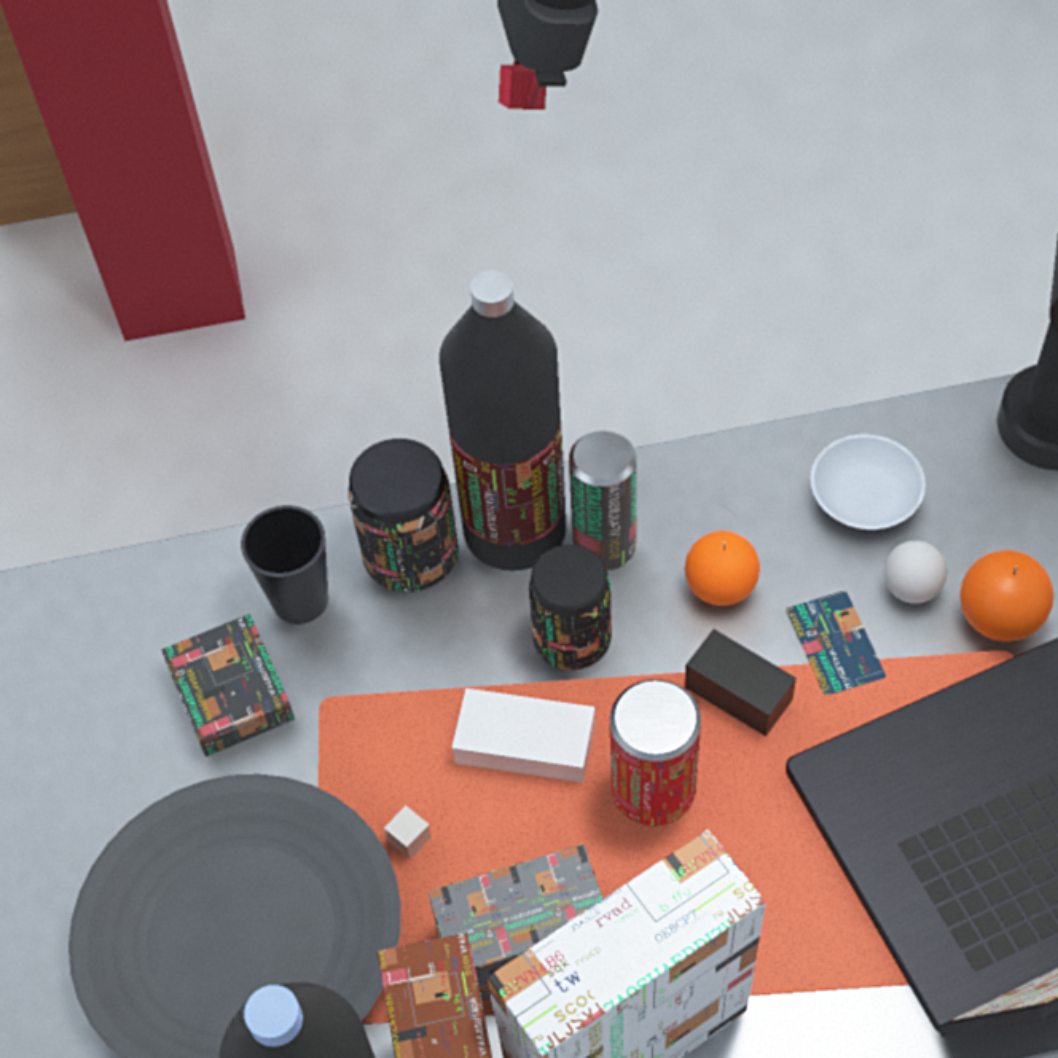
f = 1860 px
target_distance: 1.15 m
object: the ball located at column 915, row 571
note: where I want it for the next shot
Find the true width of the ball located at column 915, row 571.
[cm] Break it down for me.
Distance from the camera ≈ 149.2 cm
Edges: (885, 572), (945, 572)
Apparent span = 945 − 885 = 60 px
Actual span = distance from the camera × apparent span ÷ focal length = 149.2 × 60 ÷ 1860 = 4.8 cm
